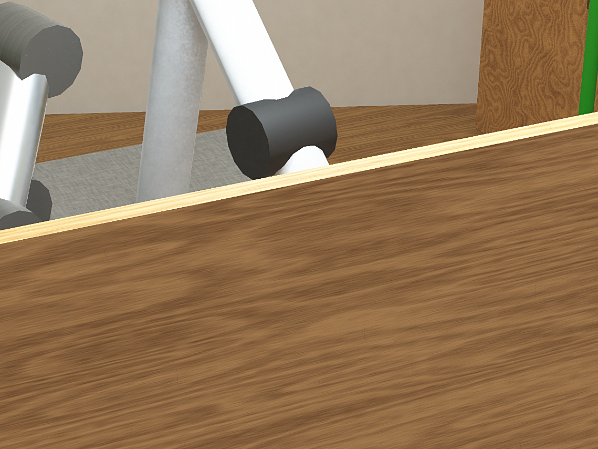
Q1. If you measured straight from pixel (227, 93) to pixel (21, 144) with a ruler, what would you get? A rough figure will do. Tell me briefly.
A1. Just about 2.5 metres.

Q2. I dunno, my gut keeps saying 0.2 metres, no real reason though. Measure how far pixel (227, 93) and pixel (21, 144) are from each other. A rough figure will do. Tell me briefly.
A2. About 2.5 metres, straight-line.

